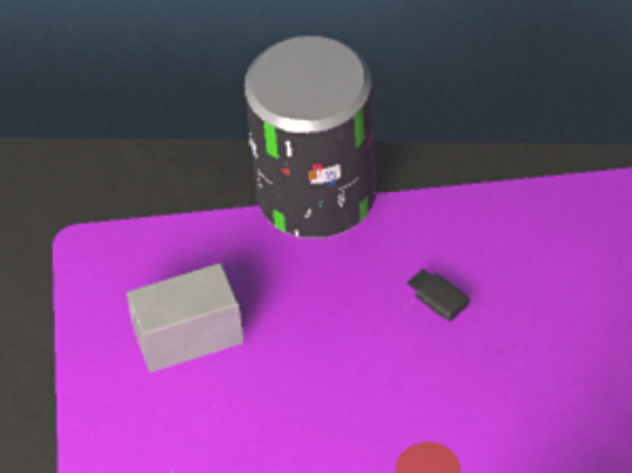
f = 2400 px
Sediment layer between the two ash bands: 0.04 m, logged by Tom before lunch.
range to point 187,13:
1.88 m
